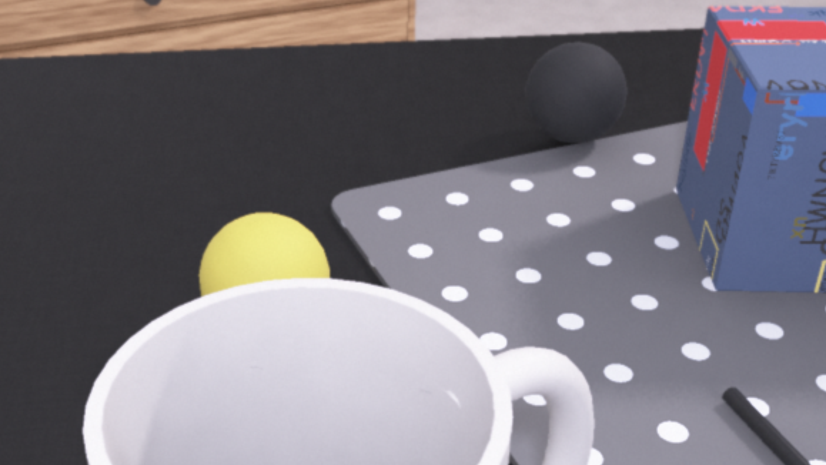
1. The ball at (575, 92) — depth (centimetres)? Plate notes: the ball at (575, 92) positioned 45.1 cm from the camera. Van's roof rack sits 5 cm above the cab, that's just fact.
45.1 cm
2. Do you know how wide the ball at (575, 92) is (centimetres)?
4.2 cm
